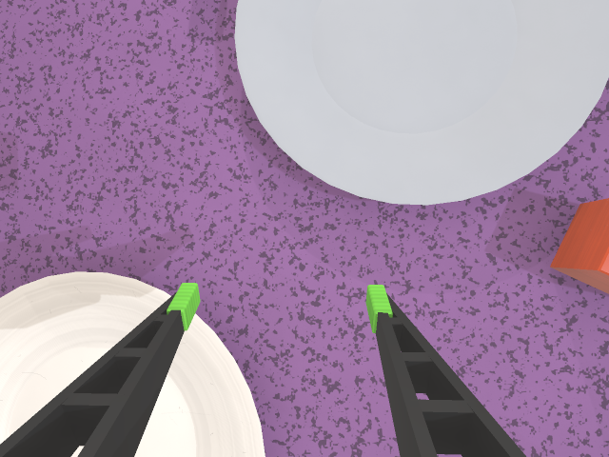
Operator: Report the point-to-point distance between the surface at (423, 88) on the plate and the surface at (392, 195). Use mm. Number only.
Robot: 83
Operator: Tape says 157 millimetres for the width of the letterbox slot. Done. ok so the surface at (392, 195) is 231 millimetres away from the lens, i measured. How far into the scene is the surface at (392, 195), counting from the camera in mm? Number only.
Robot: 231
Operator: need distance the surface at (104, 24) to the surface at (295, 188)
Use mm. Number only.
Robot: 202
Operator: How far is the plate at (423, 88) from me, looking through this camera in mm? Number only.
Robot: 250
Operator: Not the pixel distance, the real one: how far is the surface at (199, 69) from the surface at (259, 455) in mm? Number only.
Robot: 272
